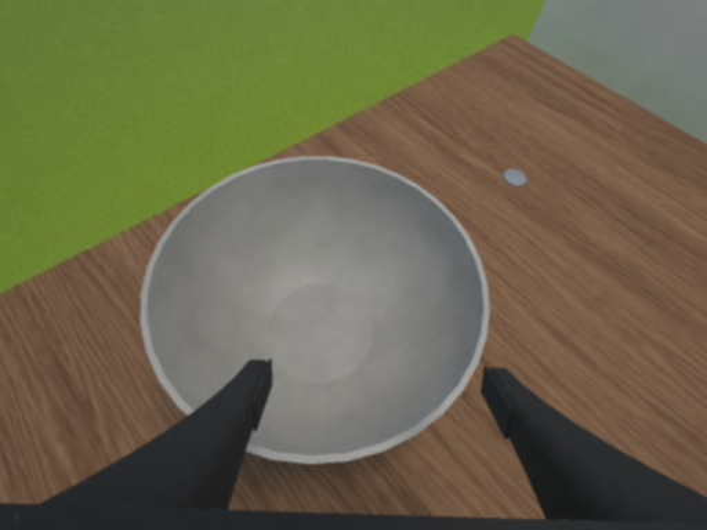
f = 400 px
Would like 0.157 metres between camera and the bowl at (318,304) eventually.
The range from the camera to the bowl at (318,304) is 0.277 metres.
